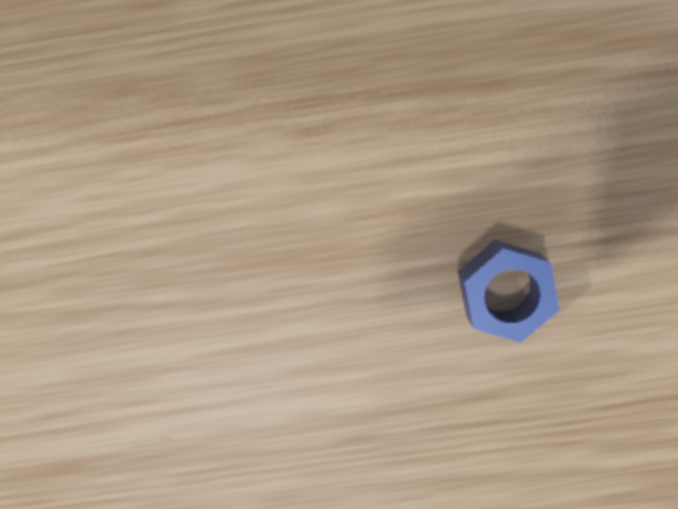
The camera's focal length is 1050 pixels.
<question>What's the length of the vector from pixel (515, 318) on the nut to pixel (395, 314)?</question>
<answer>Taking depth into account, pixel (515, 318) on the nut and pixel (395, 314) are 0.7 inches apart.</answer>
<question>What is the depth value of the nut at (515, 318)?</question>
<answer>The distance between the lens and the nut at (515, 318) is 6.3 inches.</answer>
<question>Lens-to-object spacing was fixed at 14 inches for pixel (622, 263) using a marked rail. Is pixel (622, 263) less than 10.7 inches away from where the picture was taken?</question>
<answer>No.</answer>
